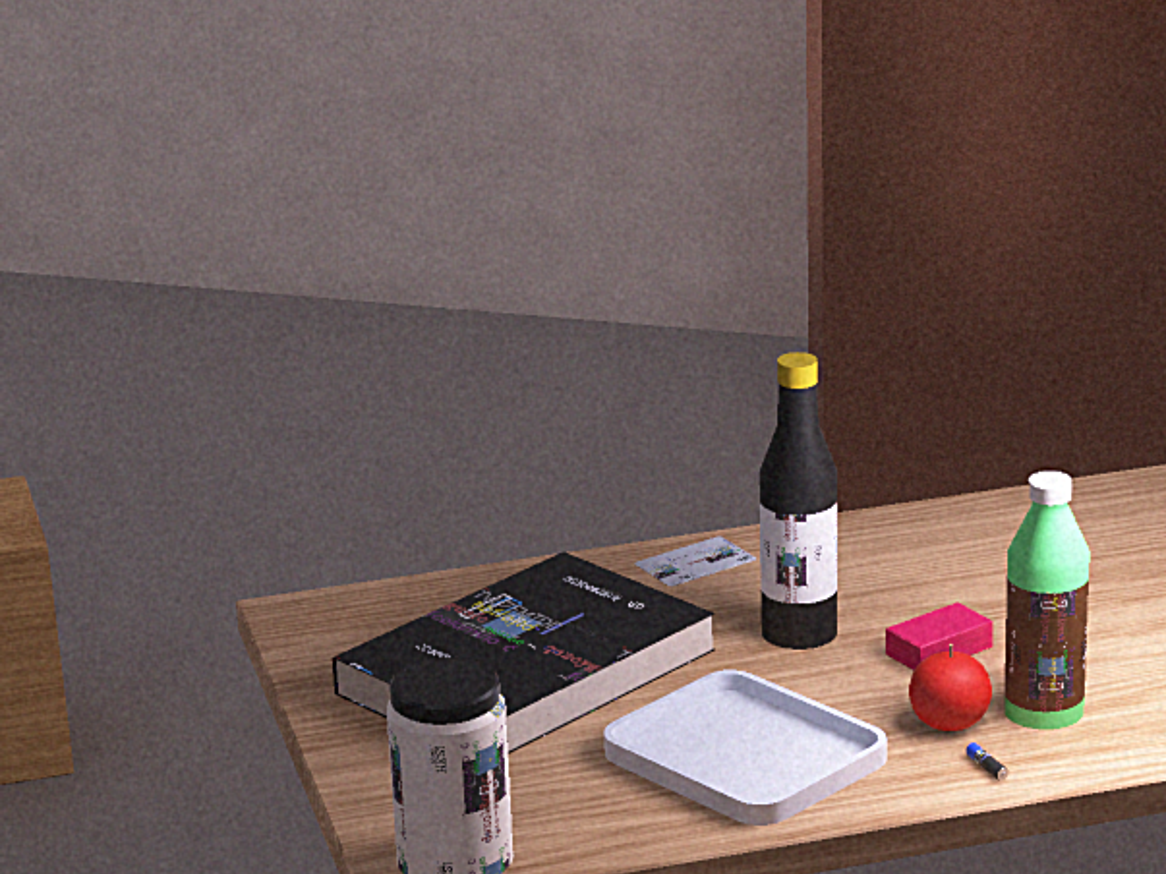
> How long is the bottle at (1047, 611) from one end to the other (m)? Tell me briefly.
close to 0.2 m
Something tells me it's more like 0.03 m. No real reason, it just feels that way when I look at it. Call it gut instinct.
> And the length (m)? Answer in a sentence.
It comes to about 0.2 m.
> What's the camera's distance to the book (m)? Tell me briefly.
Around 2.73 m.
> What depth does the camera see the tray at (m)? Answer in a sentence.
I'd estimate 2.65 m.
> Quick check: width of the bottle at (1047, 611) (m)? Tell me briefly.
Looks like 0.06 m.
